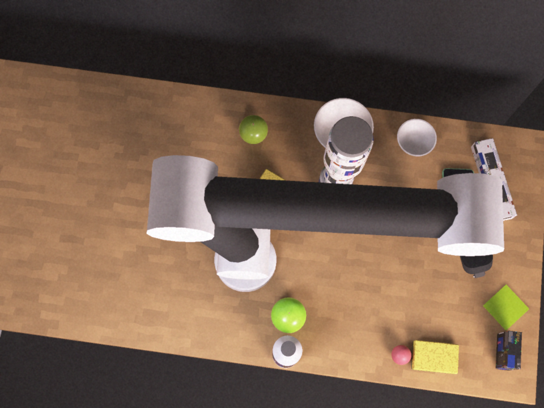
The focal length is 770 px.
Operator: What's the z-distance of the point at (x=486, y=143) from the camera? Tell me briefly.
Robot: Close to 178 cm.
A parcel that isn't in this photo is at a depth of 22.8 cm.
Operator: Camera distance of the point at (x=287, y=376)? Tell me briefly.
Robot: It's about 256.7 cm away.
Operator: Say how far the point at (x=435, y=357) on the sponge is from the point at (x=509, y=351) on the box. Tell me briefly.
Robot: Close to 15.5 cm.
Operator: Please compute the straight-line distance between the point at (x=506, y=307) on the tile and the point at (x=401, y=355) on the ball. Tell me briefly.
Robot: It comes to 27.2 cm.
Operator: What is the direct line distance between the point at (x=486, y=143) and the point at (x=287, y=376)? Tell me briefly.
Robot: About 115.6 cm.
